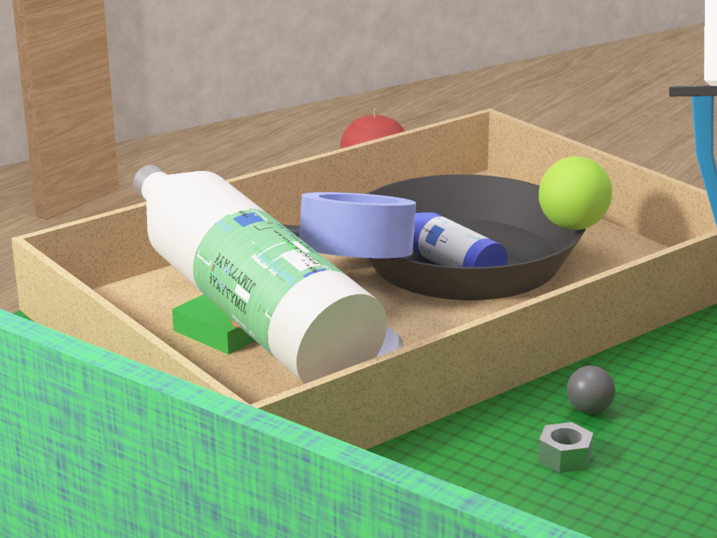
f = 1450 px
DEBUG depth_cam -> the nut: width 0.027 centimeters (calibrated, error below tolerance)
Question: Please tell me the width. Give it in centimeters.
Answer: 0.027 centimeters can't be right. It looks like about 4 centimeters.

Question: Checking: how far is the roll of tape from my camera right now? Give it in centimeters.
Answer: 130.7 centimeters.

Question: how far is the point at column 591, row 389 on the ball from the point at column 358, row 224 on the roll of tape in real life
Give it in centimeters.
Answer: 26.4 centimeters.

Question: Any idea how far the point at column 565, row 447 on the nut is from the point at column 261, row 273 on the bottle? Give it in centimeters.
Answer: 27.6 centimeters.

